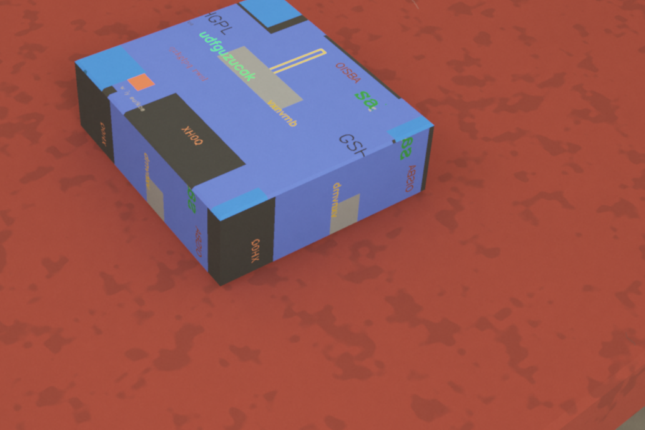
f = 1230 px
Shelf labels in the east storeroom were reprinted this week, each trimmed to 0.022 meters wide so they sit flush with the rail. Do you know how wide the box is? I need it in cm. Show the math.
Depth ≈ 37.8 cm
Edges: (130, 182), (367, 69)
Apparent span = sqrt((367 - 130)^2 + (182 - 69)^2) = 263 px
Real span = depth * apparent span / focal length = 37.8 * 263 / 1230 = 8.1 cm
